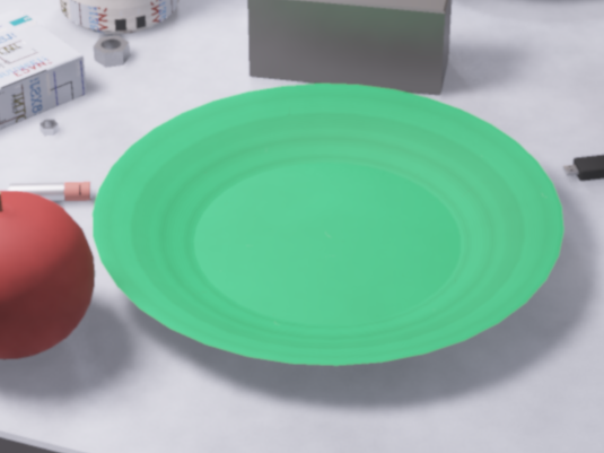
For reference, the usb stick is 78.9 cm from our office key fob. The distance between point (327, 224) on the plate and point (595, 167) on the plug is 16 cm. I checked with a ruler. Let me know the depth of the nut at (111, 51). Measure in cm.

About 110.6 cm.

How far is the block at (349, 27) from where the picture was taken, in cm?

About 106.6 cm.

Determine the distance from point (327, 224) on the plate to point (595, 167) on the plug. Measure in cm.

16 cm.

